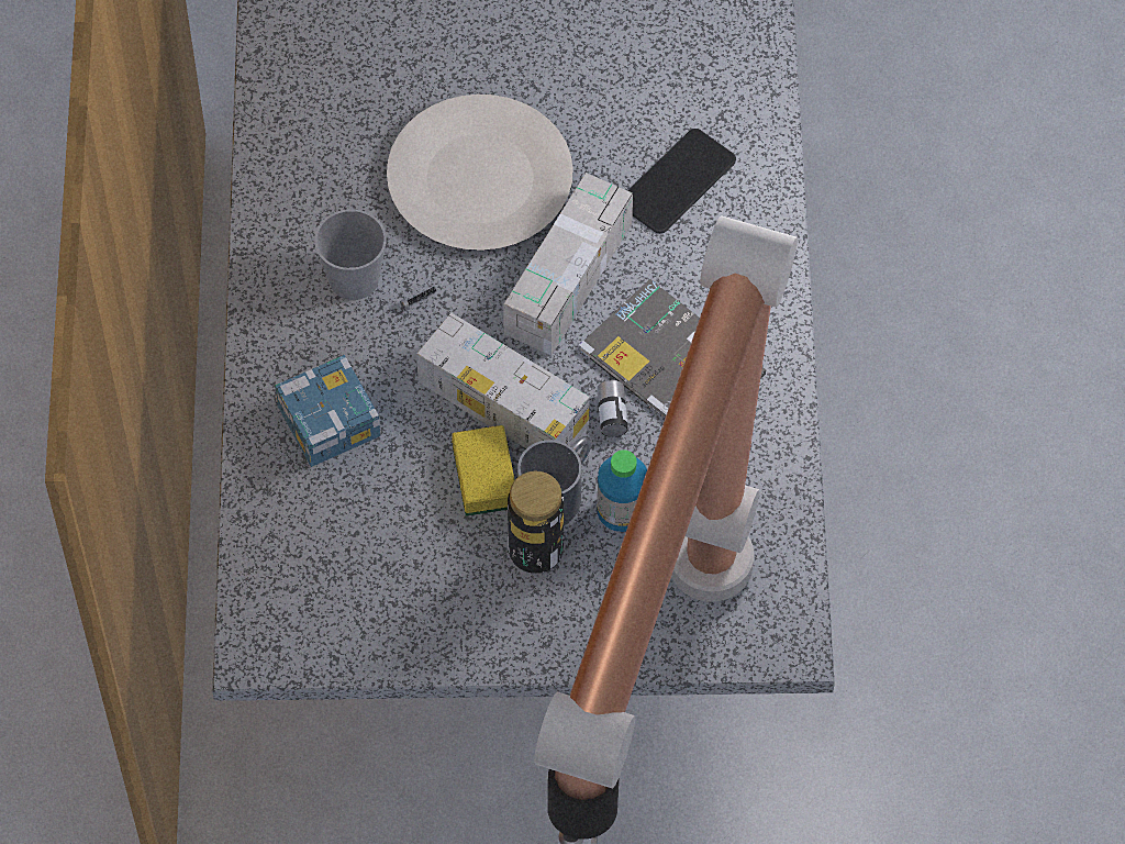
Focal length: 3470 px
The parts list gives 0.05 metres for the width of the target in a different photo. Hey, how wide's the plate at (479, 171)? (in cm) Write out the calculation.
Distance ≈ 438.2 cm
Edges: (387, 171), (571, 171)
Apparent size = 571 - 387 = 184 px
Physical size = distance × apparent size / focal length = 438.2 × 184 / 3470 = 23.2 cm
